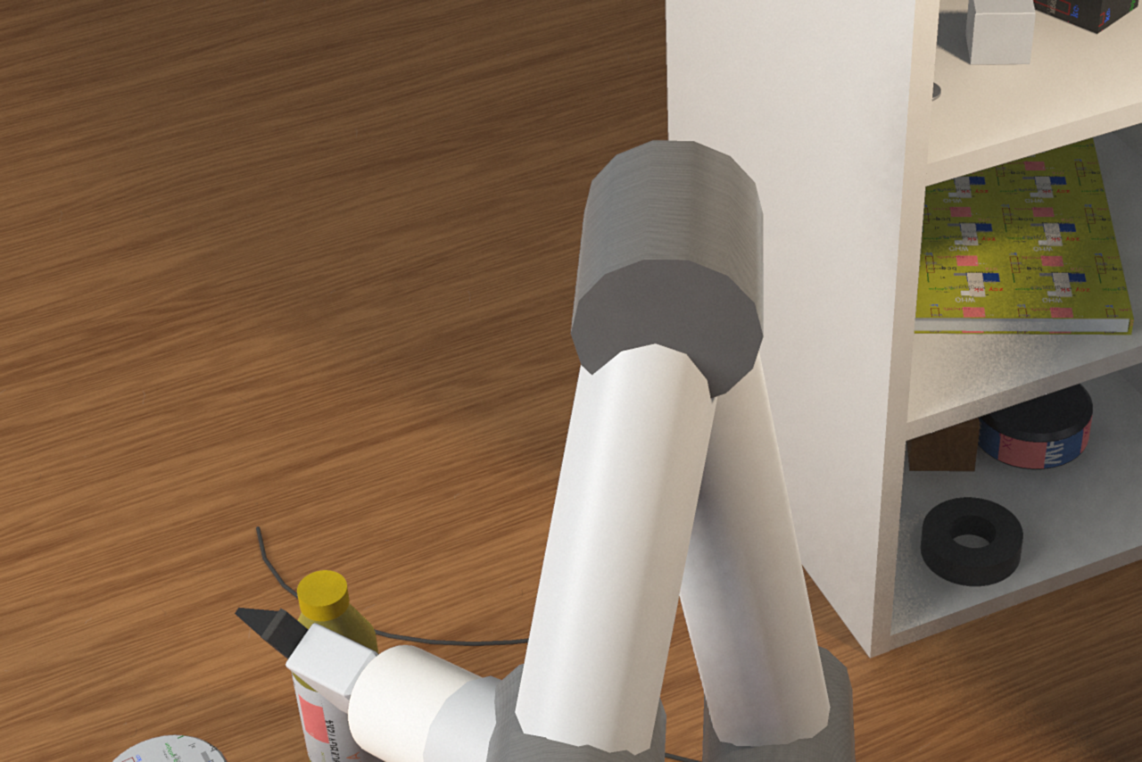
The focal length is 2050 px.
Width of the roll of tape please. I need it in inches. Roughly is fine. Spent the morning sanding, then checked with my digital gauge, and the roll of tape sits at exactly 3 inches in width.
3 inches wide.

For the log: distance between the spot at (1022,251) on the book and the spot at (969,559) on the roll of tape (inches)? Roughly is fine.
9 inches

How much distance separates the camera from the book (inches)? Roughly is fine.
Depth: 60 inches.

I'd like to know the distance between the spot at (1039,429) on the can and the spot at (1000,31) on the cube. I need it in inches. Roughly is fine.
17 inches

